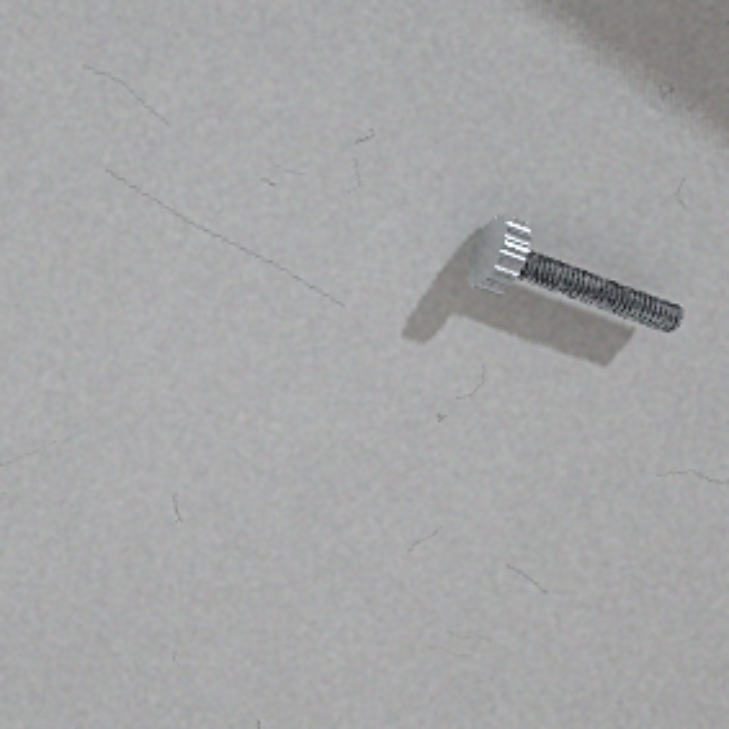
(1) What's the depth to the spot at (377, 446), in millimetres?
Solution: 206 mm
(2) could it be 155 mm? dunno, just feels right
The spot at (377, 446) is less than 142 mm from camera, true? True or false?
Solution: False
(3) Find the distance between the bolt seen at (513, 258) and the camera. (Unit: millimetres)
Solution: 176 mm
